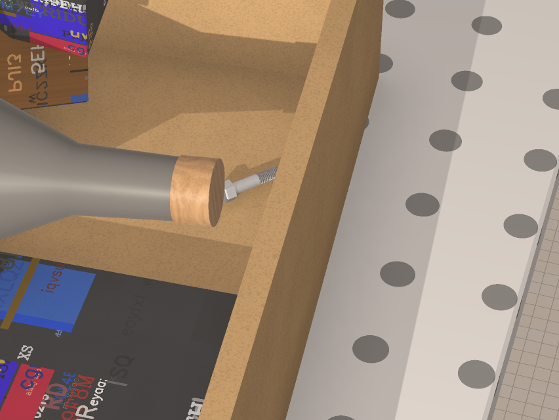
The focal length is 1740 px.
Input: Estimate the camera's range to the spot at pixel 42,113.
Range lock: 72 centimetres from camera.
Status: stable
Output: 72 centimetres
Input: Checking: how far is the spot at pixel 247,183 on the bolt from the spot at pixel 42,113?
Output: about 9.8 centimetres
